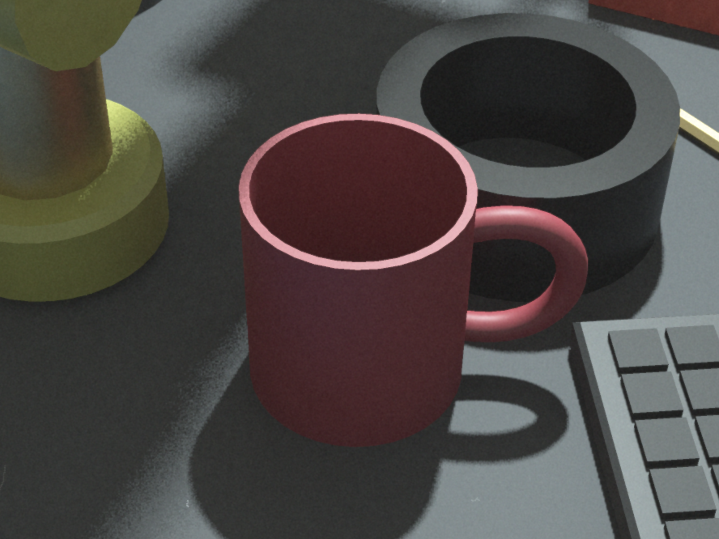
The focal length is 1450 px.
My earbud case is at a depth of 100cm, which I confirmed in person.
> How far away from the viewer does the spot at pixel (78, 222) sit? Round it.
around 48cm
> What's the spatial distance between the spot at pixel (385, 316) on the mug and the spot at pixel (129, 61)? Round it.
around 23cm
